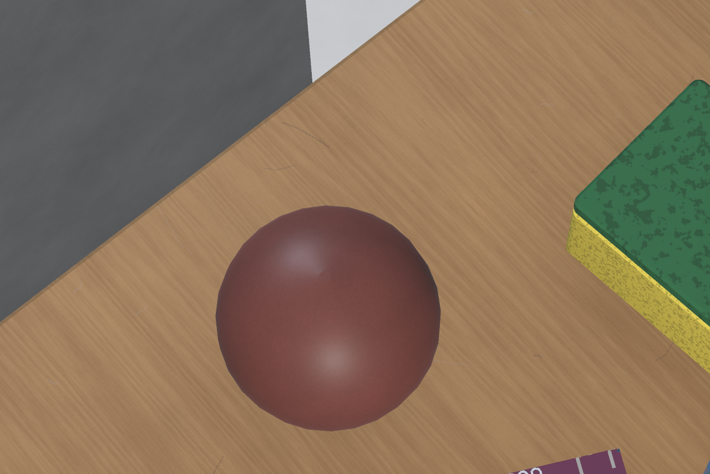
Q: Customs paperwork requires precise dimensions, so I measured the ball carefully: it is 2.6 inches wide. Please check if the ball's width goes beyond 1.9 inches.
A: Yes
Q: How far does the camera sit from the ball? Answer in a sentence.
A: The camera is 23.5 inches from the ball.
